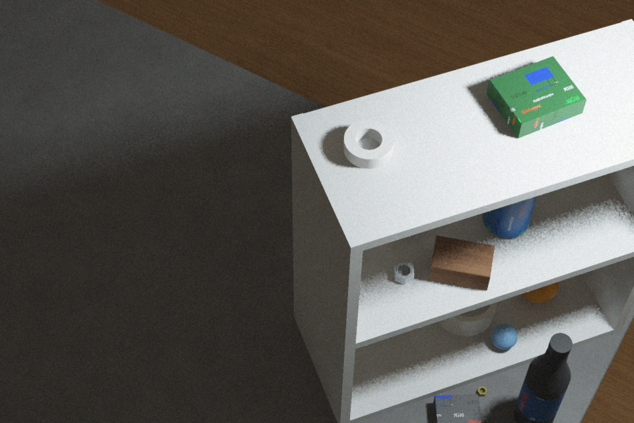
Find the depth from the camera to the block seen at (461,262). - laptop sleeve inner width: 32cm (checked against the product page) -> about 160cm
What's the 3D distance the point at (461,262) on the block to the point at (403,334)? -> about 29cm
